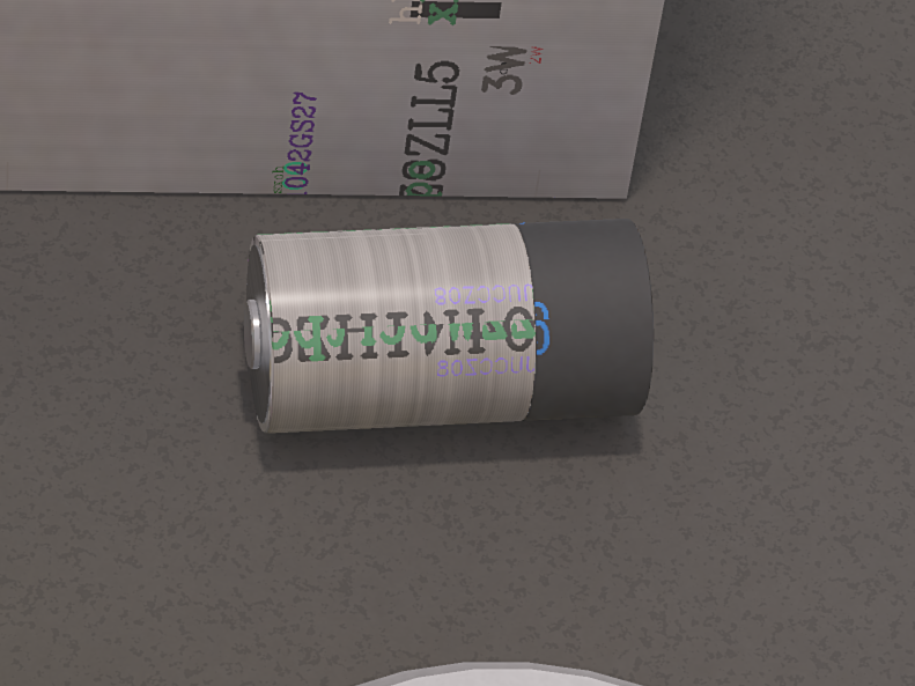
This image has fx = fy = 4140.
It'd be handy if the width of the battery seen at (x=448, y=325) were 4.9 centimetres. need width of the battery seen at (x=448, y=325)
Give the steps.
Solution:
Depth ≈ 53.7 cm
Endpoints: (444, 227), (453, 424)
Apparent span = sqrt((453 - 444)^2 + (424 - 227)^2) = 197 px
True span = depth * apparent span / focal length = 53.7 * 197 / 4140 = 2.6 cm
